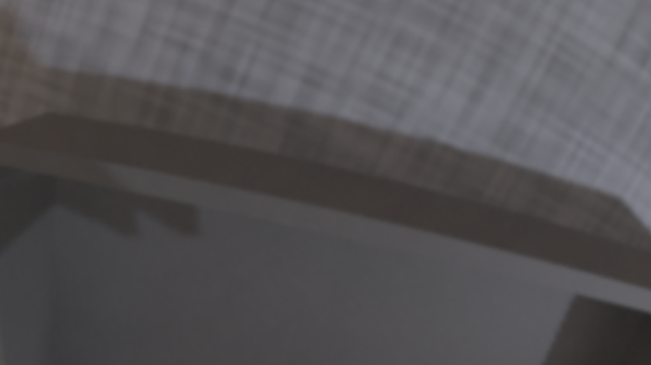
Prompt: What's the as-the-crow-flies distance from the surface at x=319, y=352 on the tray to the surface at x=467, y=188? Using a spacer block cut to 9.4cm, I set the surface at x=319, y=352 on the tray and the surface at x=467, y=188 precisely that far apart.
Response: Straight line: 9.4cm.

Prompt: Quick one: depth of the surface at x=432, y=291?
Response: 21cm from the camera.

